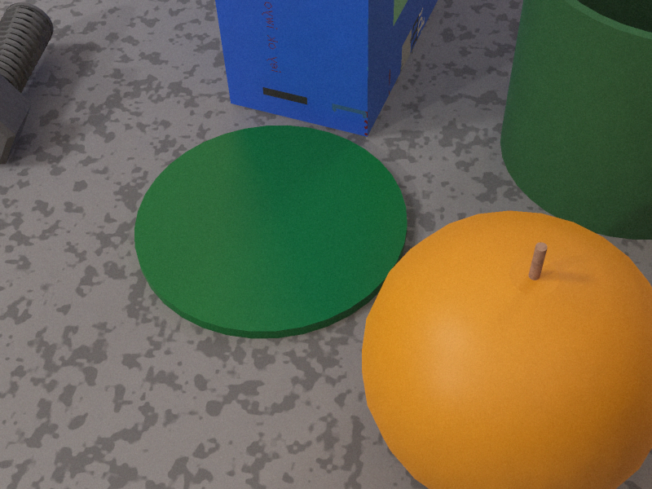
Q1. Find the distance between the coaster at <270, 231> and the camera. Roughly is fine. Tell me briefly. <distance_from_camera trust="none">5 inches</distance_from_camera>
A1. 11 inches.

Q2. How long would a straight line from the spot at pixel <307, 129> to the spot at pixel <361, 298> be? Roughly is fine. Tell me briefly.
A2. ~3 inches

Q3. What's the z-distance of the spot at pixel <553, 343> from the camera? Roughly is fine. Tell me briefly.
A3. It's roughly 7 inches from the lens.

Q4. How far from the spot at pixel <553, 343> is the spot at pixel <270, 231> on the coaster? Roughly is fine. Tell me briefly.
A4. roughly 5 inches

